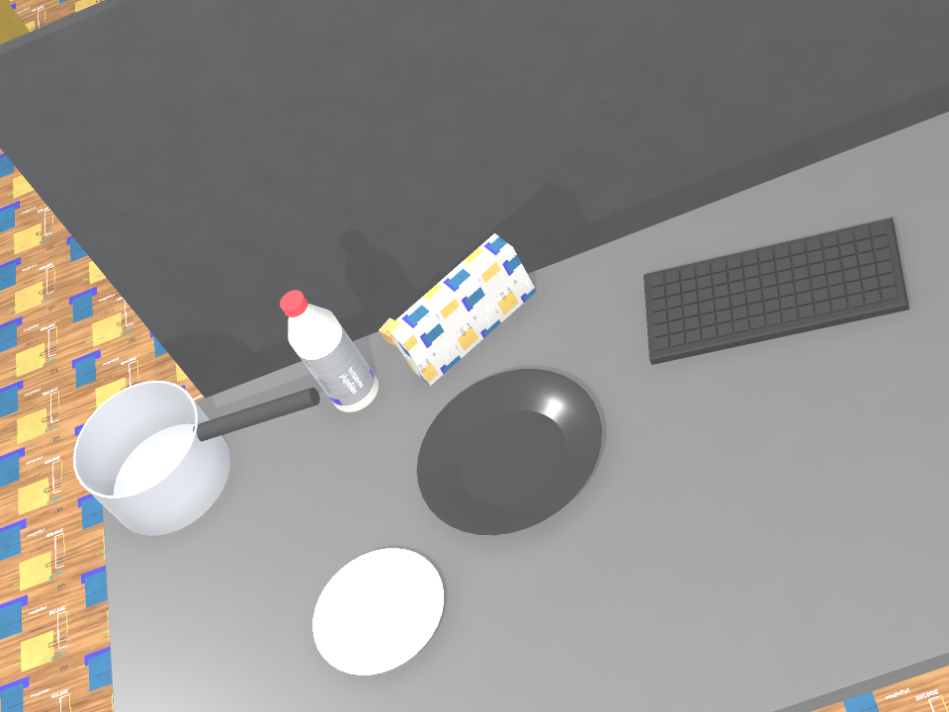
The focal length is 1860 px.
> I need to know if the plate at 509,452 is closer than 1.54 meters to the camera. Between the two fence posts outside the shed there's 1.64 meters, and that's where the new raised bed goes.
no
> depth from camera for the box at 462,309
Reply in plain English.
The camera is 2.24 meters from the box at 462,309.
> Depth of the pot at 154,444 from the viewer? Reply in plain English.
It's 2.38 meters away.
